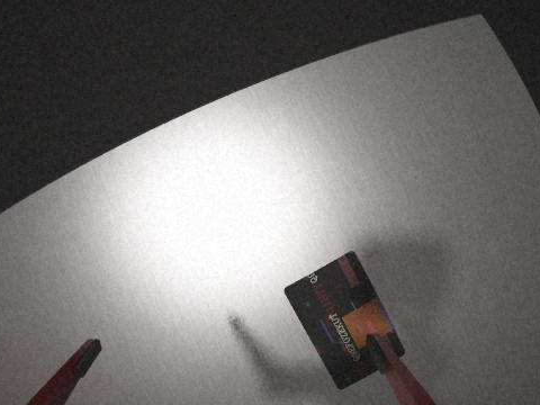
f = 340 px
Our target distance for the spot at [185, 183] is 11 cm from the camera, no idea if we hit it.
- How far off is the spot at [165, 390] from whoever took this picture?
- 21.4 cm
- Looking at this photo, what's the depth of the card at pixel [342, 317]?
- 21.3 cm
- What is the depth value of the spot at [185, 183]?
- 22.9 cm
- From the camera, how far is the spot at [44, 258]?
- 23 cm
